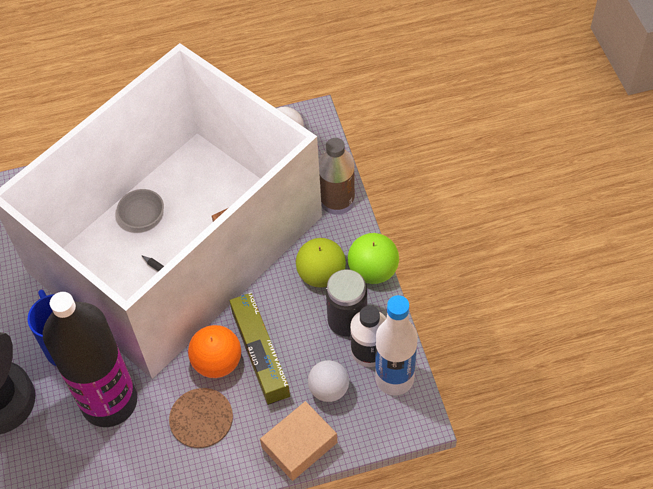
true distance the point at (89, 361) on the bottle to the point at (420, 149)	1.44 m
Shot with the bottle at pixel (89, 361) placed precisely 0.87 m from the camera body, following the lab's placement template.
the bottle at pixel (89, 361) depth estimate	0.87 m
